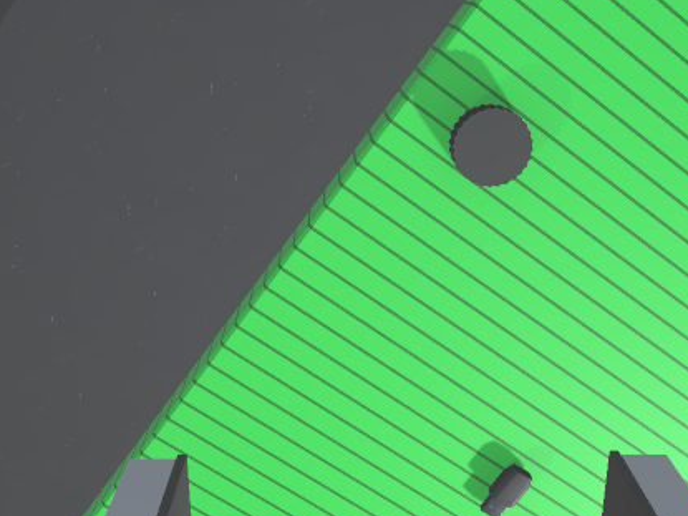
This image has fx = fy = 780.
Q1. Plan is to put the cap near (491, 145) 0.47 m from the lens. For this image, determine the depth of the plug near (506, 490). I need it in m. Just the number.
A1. 0.457

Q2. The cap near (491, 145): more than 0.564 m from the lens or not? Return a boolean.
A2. False

